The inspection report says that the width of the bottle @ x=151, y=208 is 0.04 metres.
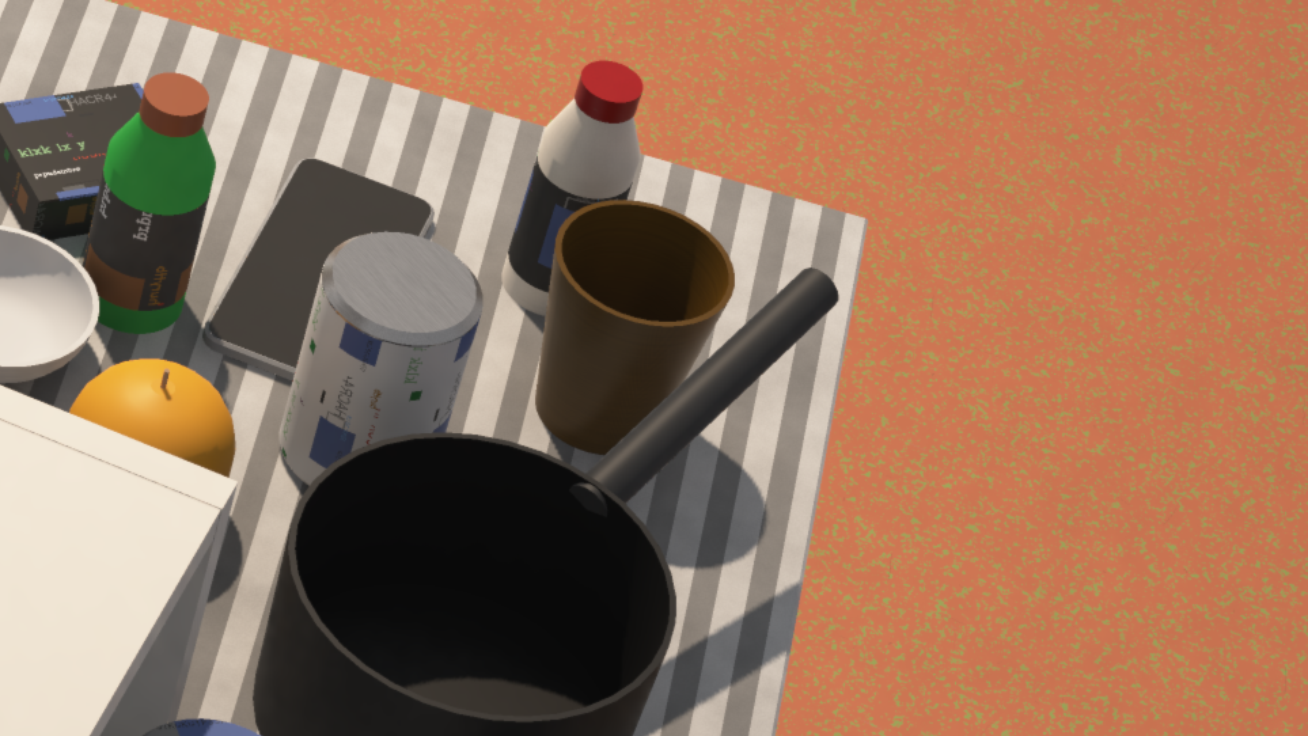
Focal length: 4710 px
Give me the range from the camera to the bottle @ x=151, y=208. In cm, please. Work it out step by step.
Actual size = 4.0 cm (from the question)
Endpoints: (99, 190), (204, 215)
Size in pixels = sqrt((204 - 99)**2 + (215 - 190)**2) = 108 px
Depth = focal length * actual size / size in pixels = 4710 * 4.0 / 108 = 174.4 cm
